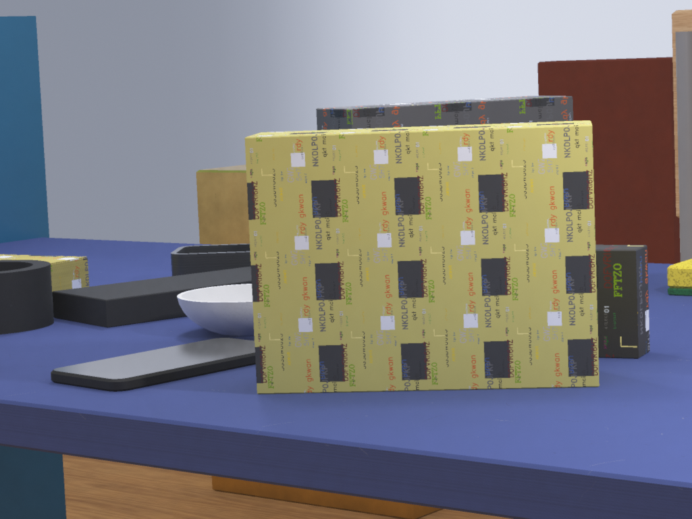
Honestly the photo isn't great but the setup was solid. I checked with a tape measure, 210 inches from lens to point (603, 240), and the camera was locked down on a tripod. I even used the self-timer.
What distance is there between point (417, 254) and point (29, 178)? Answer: approximately 55 inches
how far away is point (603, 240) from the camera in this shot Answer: 210 inches
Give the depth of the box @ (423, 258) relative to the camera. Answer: approximately 54 inches
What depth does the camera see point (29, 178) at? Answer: approximately 106 inches
